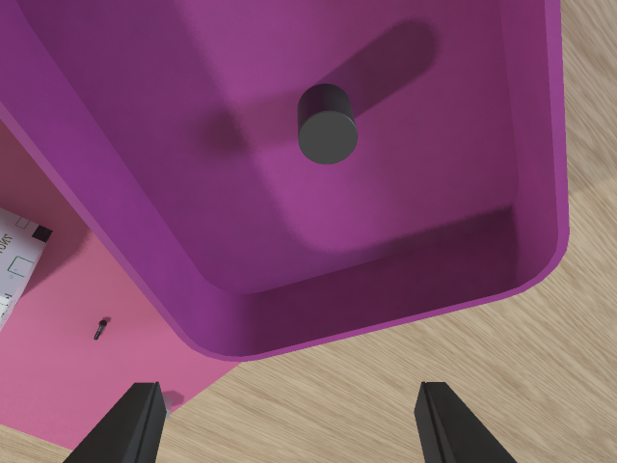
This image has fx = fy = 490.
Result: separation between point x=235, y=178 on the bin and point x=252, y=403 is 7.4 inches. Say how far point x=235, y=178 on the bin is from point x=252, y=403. 7.4 inches
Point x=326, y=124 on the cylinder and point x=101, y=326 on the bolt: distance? 7.4 inches
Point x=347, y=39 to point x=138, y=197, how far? 4.5 inches
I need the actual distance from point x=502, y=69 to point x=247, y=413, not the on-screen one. 10.9 inches
